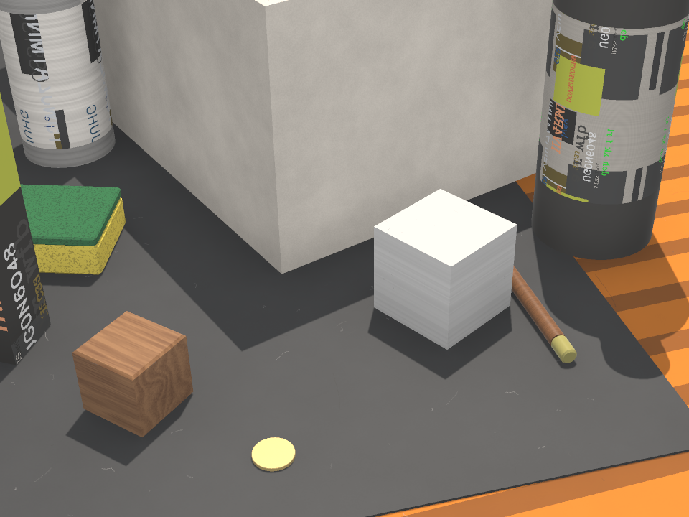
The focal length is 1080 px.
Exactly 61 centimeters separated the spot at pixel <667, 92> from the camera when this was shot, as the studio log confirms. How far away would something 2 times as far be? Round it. 122 centimeters.
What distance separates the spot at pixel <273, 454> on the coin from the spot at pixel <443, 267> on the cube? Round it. 13 centimeters.
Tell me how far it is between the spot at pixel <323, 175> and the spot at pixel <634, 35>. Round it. 19 centimeters.
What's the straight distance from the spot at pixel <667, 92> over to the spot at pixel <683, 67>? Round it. 31 centimeters.
